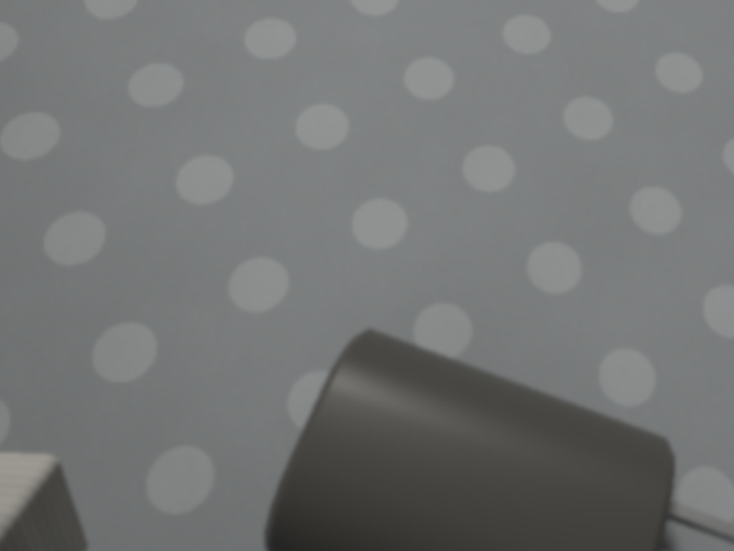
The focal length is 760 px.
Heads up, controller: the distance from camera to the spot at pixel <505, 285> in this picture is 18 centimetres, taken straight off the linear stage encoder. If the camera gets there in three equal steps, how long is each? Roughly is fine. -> 6 centimetres
